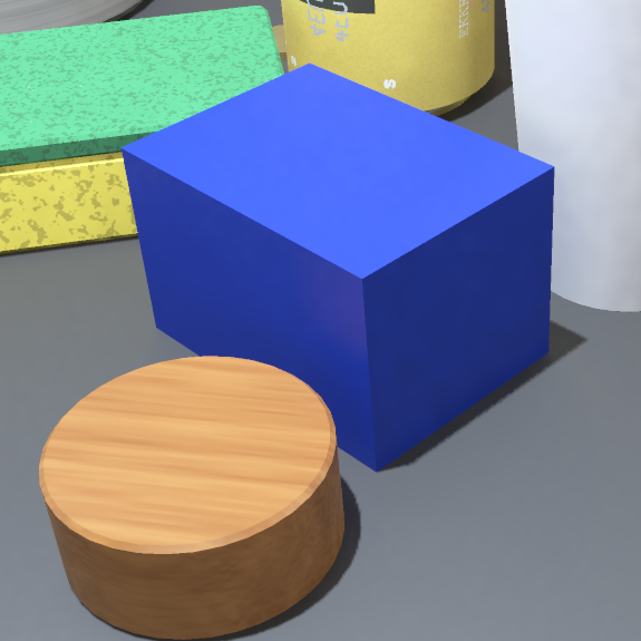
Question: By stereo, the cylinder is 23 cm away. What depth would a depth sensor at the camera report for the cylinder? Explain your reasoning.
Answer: Depth = 23.0 cm (your figure)
So the depth is 23.0 cm.
